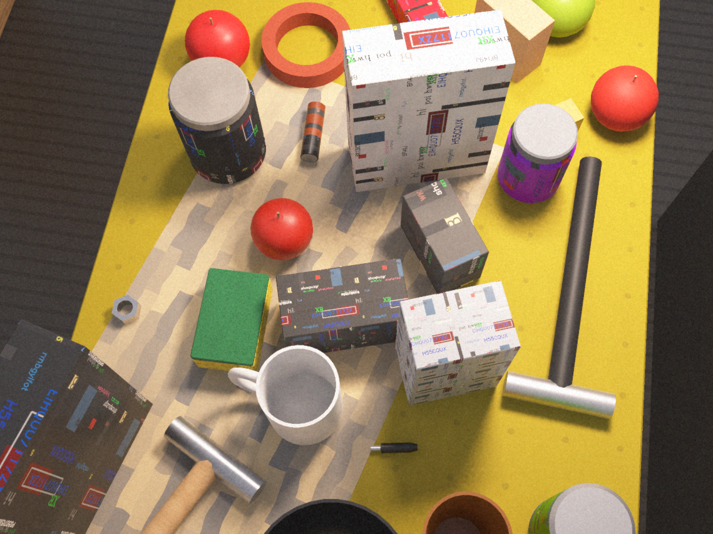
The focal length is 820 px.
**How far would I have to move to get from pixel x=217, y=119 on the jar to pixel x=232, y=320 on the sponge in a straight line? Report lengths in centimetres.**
About 20.4 cm

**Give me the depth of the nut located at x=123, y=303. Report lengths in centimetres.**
About 88.9 cm

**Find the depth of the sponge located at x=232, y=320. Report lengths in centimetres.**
About 84.5 cm

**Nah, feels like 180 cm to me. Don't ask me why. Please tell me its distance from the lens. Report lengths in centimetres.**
About 84.5 cm

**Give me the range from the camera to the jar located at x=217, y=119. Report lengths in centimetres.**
About 82.9 cm

